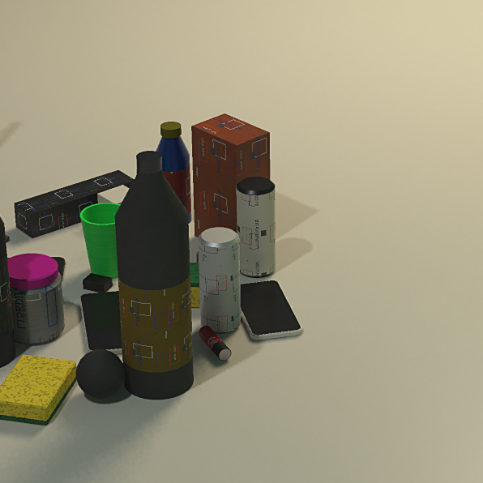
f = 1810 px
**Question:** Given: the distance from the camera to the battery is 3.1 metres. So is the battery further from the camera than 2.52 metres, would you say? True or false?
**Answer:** true

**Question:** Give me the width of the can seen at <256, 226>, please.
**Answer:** 0.07 metres

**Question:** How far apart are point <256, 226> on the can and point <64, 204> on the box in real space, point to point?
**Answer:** 0.44 metres

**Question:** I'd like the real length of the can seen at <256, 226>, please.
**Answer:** 0.19 metres

